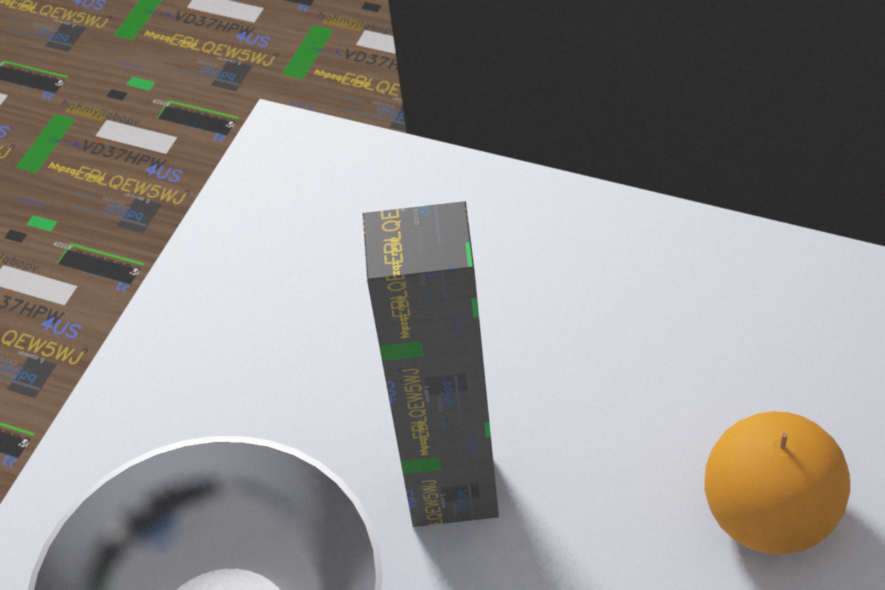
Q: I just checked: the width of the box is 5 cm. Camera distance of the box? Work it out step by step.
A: Physical size ≈ 5.0 cm (your figure)
Opposite edges: (384, 370), (483, 359)
Size in the image = √((483 - 384)² + (370 - 359)²) = 100 px
Focal length ≈ 1570 px
Depth = focal length × physical size / size in the image = 1570 × 5.0 / 100 = 78.5 cm
